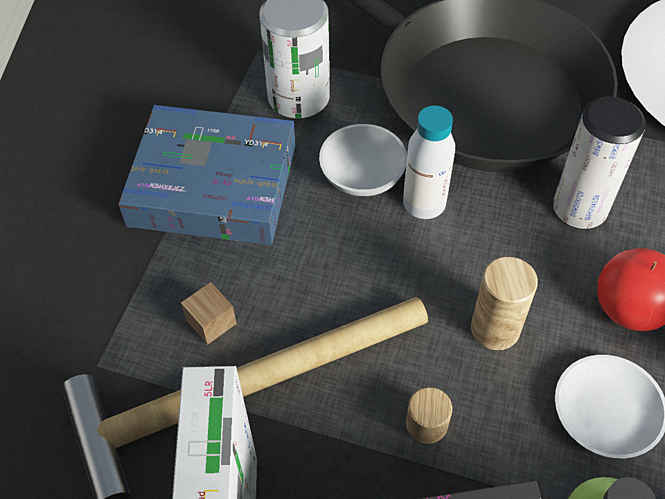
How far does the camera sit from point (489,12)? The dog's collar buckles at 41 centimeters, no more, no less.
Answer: approximately 97.5 centimeters
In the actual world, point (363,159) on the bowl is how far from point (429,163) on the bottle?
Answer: approximately 12.1 centimeters
